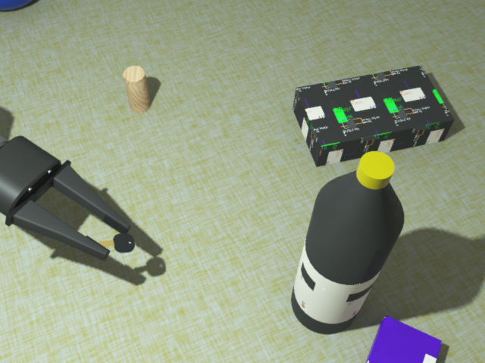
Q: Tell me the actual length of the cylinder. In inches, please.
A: 3.1 inches
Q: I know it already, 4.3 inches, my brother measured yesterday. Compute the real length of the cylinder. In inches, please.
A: 4.3 inches
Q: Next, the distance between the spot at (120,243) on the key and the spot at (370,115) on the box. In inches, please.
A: 23.4 inches
